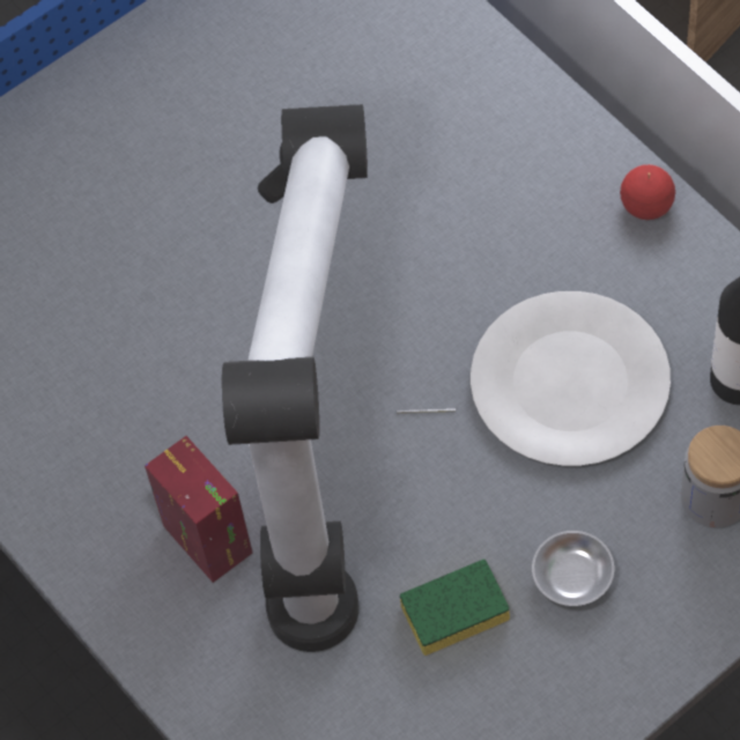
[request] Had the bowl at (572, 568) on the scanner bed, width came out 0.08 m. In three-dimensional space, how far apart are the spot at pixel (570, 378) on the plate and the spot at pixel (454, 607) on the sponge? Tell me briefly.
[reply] 0.29 m
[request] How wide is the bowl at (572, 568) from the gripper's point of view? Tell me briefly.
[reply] Based on your figure, 0.08 m.
